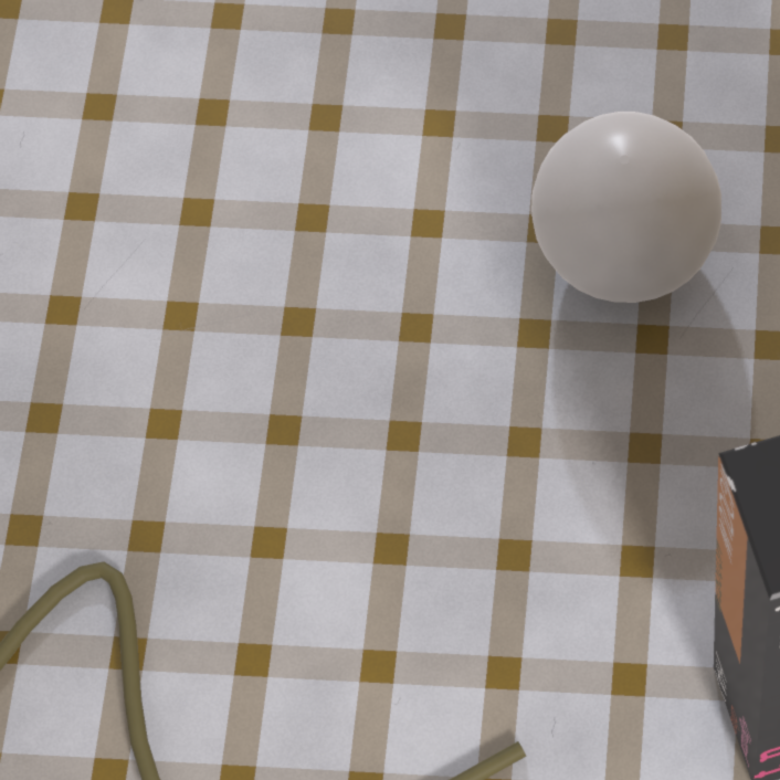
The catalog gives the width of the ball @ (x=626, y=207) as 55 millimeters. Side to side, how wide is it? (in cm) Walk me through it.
True size ≈ 5.5 cm (from the question)
Answer: 5.5 cm
